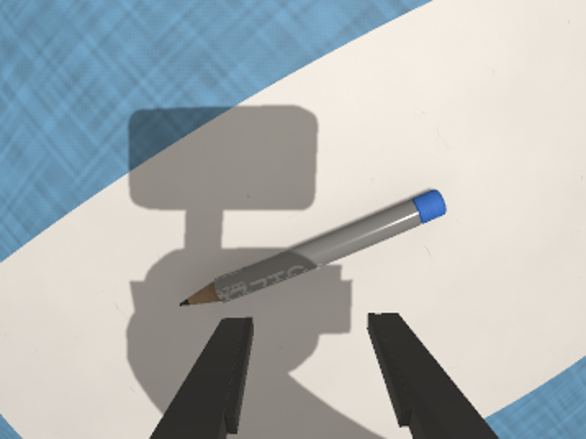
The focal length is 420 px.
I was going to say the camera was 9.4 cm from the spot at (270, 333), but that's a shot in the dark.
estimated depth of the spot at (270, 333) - 18.6 cm.
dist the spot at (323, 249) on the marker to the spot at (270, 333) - 5.1 cm.
